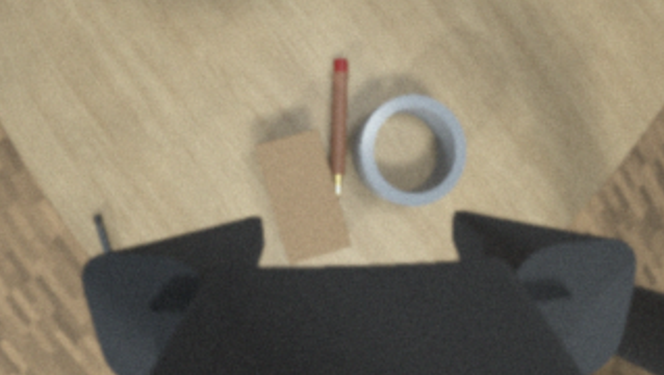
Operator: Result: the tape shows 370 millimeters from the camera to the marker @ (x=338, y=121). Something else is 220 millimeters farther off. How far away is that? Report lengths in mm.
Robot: 590 millimeters
